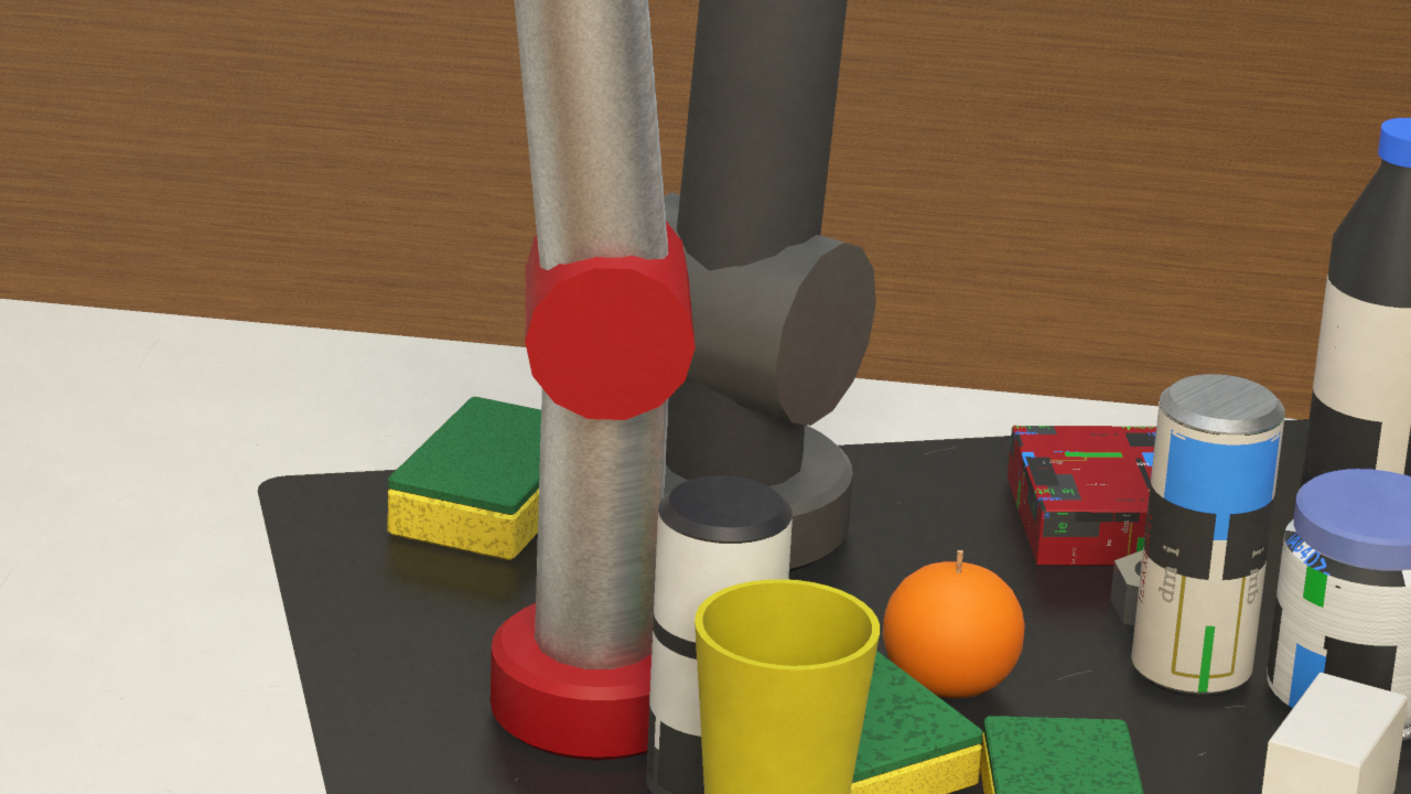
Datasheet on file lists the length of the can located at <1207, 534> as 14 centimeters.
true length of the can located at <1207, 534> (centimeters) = 14
